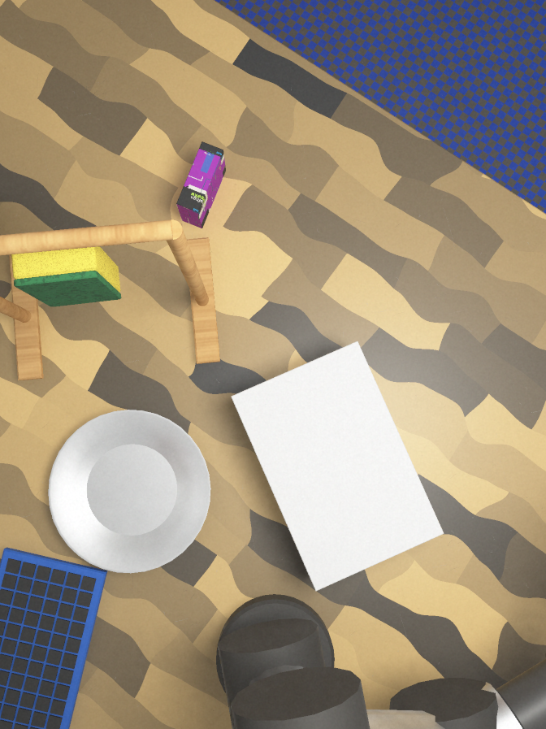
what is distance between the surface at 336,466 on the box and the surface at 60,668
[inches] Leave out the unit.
16.6

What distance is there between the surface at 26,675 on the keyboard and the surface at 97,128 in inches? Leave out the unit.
27.4

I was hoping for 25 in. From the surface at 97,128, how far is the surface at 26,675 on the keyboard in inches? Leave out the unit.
27.4

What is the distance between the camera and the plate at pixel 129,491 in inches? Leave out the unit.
36

